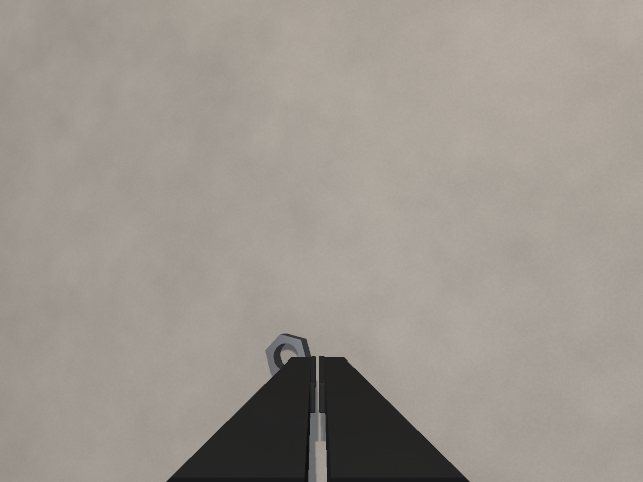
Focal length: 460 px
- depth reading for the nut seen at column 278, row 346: 189 mm
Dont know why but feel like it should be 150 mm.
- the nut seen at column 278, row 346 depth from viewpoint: 189 mm
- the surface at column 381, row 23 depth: 207 mm
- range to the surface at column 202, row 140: 222 mm
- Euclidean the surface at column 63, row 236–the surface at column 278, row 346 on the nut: 130 mm
